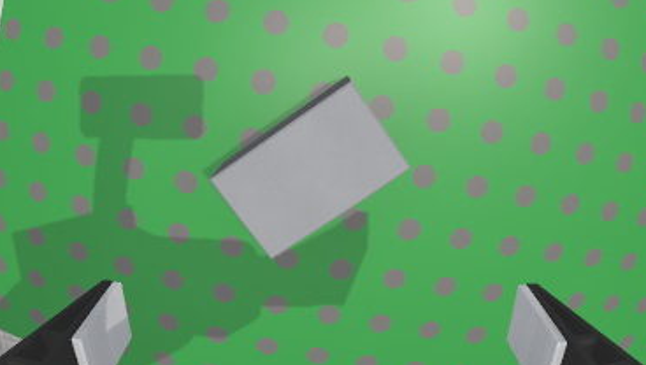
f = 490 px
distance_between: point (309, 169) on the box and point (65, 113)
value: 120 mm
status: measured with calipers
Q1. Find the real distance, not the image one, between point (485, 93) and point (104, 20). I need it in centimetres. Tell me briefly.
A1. Between point (485, 93) and point (104, 20), the distance is 17.2 cm.

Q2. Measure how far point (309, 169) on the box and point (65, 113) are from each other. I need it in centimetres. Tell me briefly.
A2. The direct distance between point (309, 169) on the box and point (65, 113) works out to 12 cm.

